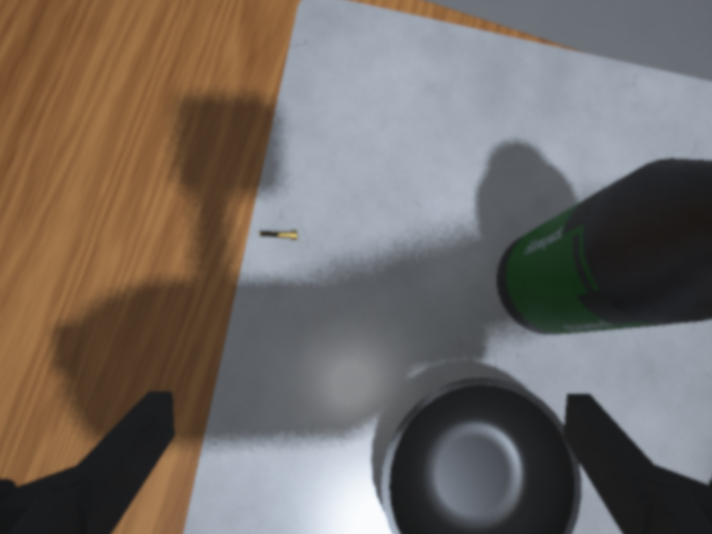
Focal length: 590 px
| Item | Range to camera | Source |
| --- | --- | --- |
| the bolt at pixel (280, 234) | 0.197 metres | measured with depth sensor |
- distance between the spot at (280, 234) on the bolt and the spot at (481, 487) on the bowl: 0.105 metres
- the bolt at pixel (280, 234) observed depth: 0.197 metres
